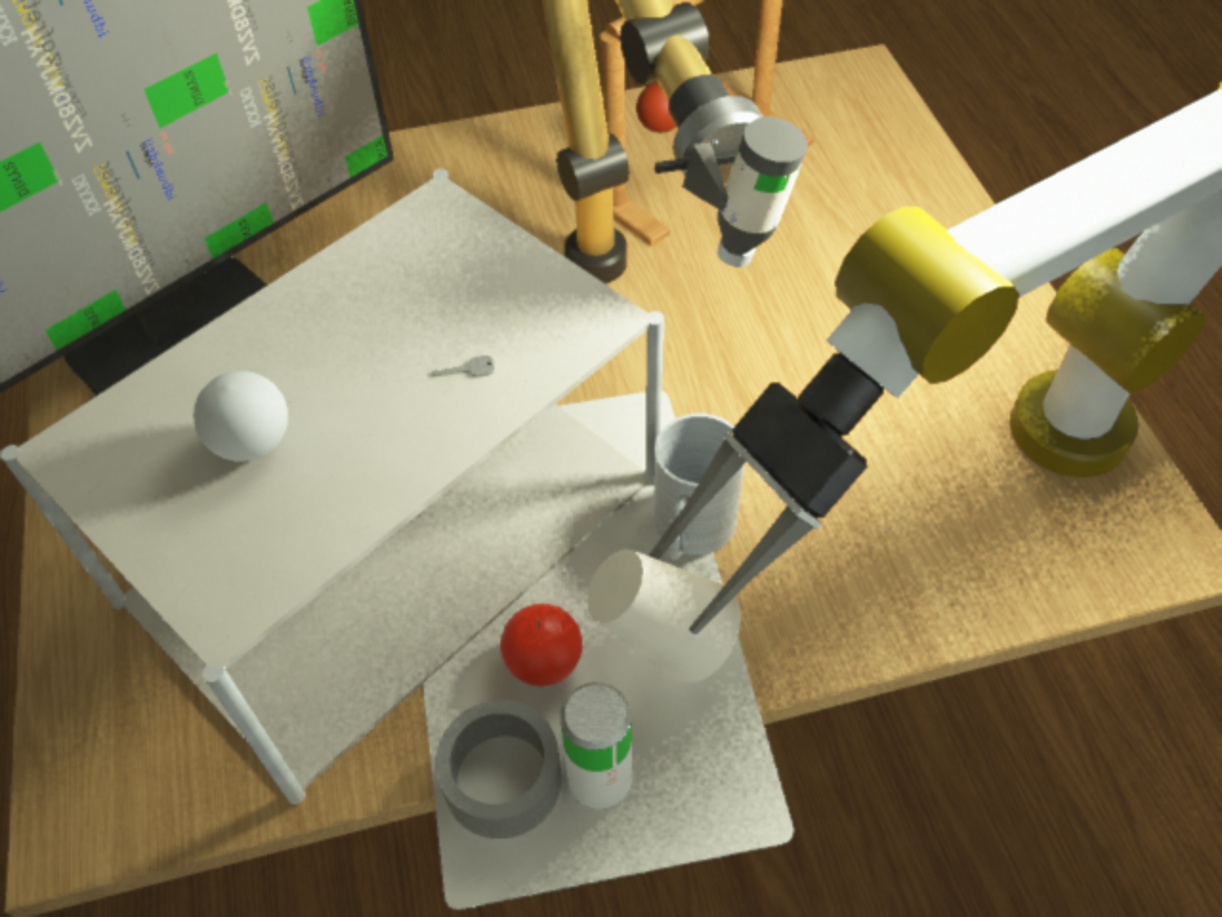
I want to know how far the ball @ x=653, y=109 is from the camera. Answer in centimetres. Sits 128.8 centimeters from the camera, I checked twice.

It's 128.8 cm away.

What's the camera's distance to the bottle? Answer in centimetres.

The camera is 86.8 cm from the bottle.

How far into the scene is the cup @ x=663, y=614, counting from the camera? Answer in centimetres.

The depth is 85.4 cm.

